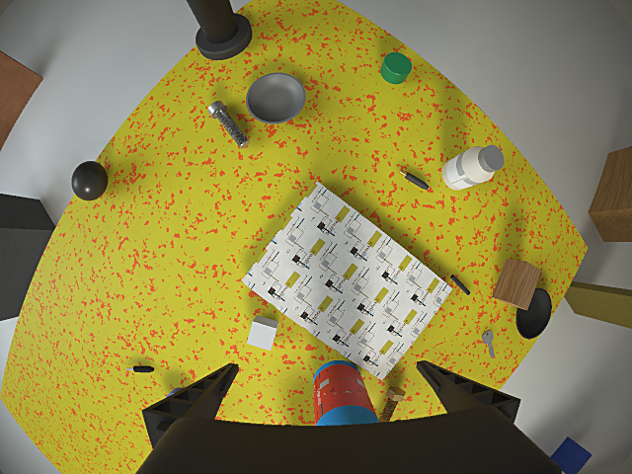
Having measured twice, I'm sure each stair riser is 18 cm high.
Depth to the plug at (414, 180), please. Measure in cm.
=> 36.9 centimetres
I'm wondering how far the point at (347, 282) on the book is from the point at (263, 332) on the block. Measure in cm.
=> 12 centimetres
